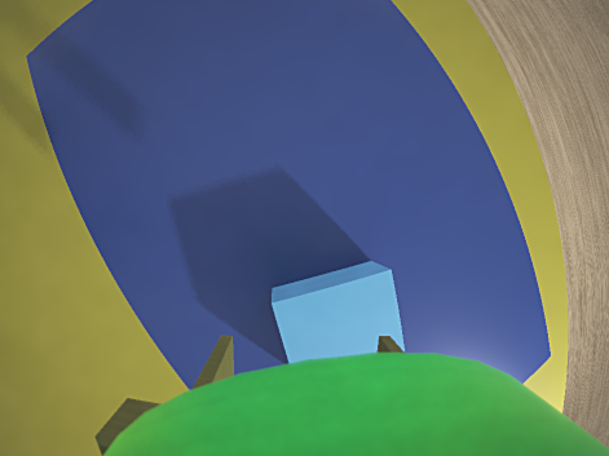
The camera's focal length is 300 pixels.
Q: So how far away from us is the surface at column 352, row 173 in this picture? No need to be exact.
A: That's 7 inches.
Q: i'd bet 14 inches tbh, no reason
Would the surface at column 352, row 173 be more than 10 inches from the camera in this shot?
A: No.
